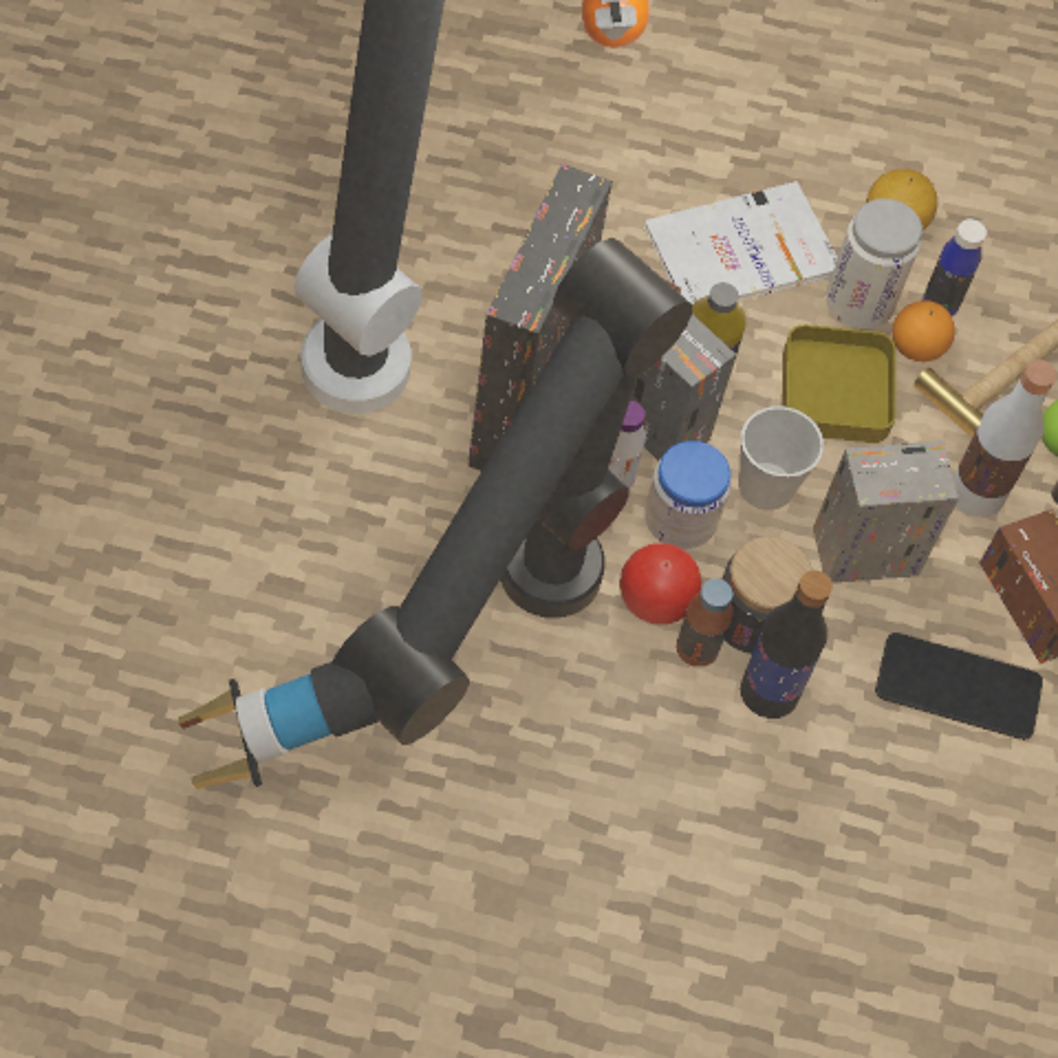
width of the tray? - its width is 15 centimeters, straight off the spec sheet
It's 15 centimeters.
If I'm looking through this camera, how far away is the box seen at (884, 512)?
The depth is 257 centimeters.
